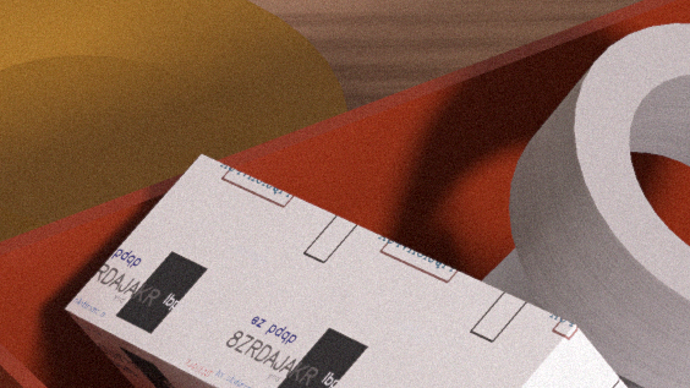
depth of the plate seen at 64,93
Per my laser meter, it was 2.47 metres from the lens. 2.47 metres.
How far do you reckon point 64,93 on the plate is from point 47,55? 0.03 metres.
